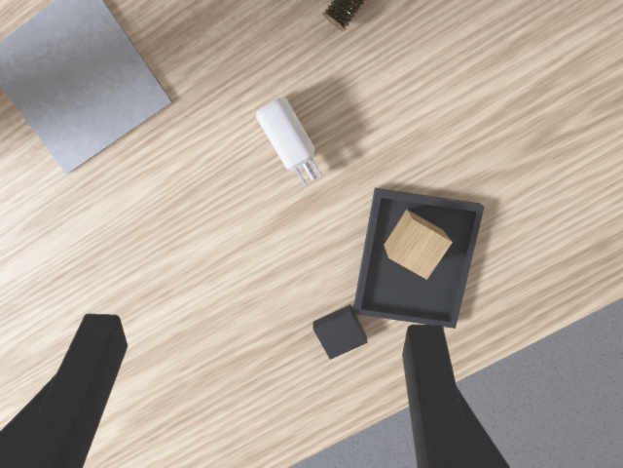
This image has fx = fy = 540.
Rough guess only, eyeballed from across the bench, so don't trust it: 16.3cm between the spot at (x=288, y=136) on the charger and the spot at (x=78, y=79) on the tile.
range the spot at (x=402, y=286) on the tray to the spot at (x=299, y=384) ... 12.2cm
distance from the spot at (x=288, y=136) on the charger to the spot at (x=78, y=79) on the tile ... 16cm
